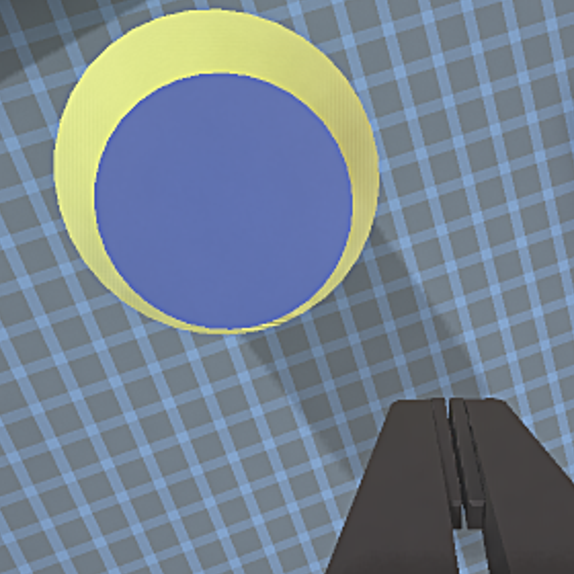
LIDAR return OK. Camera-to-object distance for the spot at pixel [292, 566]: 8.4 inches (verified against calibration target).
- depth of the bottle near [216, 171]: 2.7 inches
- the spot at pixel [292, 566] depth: 8.4 inches
